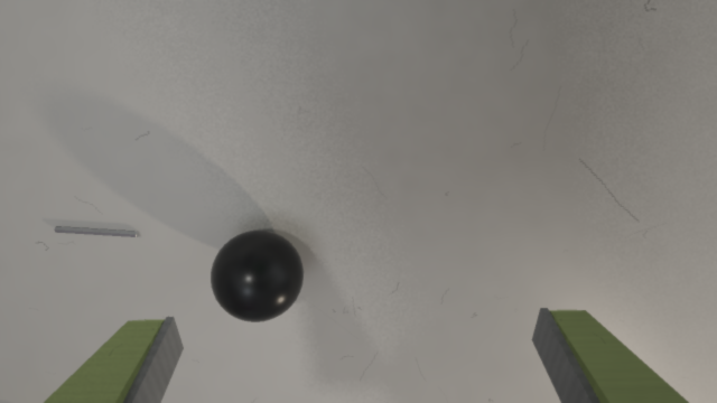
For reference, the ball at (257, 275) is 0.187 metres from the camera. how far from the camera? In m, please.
0.187 metres
